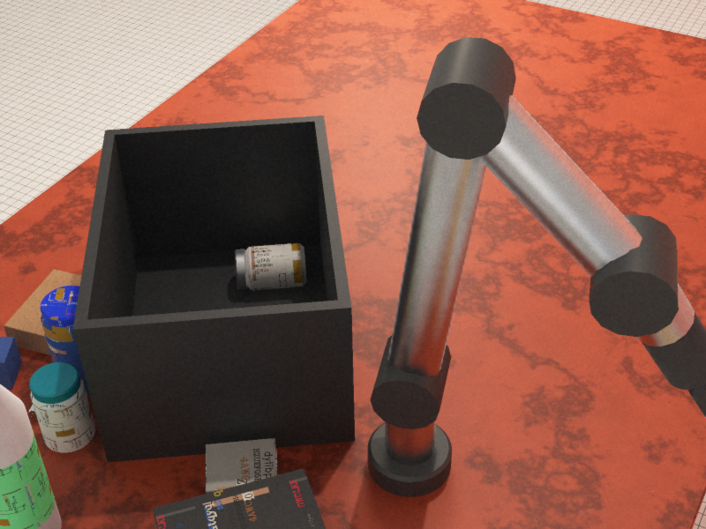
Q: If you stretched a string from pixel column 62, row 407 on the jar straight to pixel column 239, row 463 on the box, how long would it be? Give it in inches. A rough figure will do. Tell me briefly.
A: Somewhere around 9 in.
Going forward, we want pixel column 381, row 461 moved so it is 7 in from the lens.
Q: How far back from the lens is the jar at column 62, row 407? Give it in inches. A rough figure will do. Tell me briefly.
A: Estimated at 48 in.
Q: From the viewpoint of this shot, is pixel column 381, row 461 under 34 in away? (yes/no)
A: No
